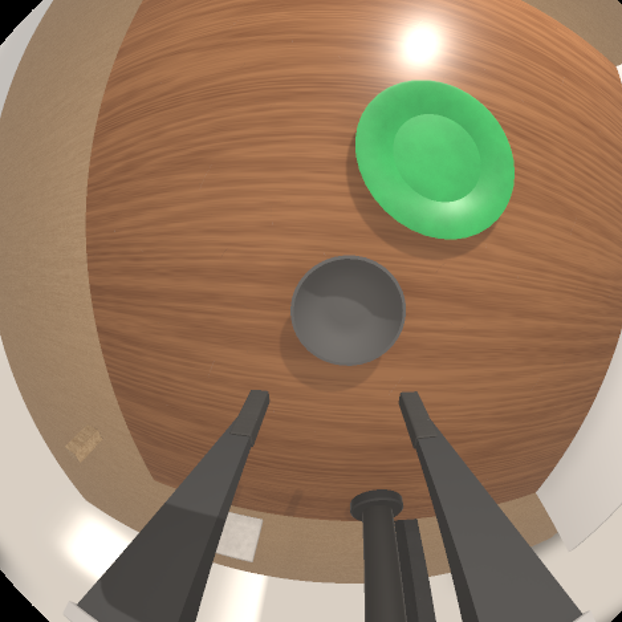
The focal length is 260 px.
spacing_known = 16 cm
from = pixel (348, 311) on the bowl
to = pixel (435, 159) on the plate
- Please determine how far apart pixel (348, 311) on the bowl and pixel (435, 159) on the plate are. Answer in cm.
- 16 cm
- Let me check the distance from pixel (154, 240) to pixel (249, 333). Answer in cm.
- Approx. 14.4 cm
